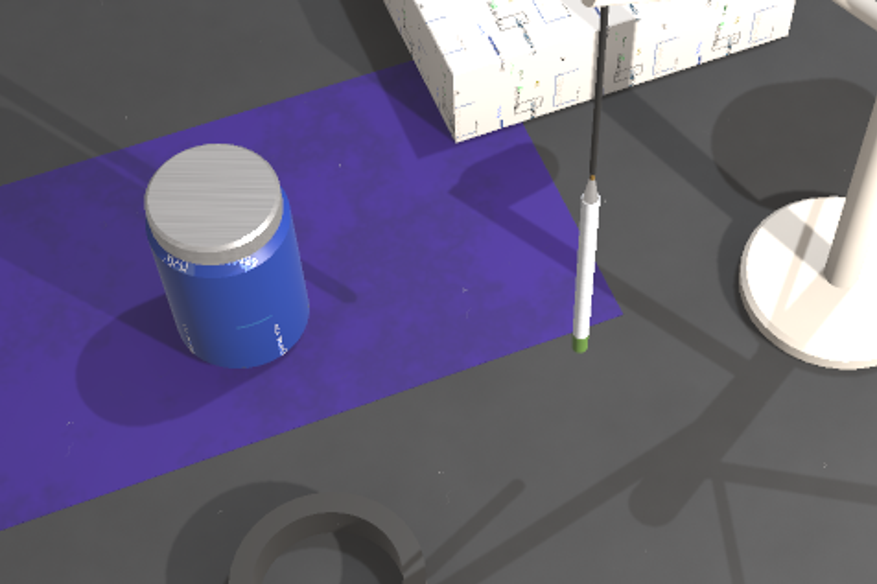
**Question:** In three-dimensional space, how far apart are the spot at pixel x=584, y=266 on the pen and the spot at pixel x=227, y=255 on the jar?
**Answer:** Approximately 189 mm.

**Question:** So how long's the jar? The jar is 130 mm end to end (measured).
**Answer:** It's 130 mm.

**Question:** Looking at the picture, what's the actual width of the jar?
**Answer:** 73 mm

